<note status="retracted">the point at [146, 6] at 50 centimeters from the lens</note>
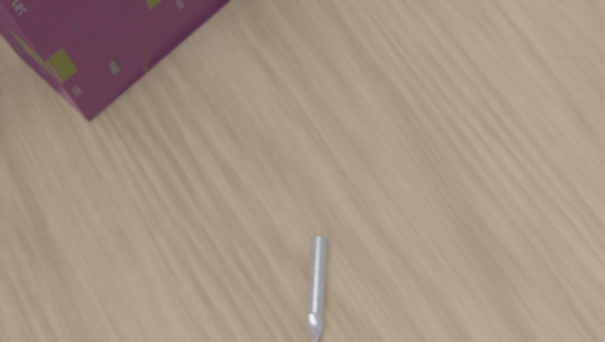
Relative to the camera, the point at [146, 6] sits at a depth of 28.7 centimeters.
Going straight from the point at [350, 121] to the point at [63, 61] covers 13.8 centimeters.
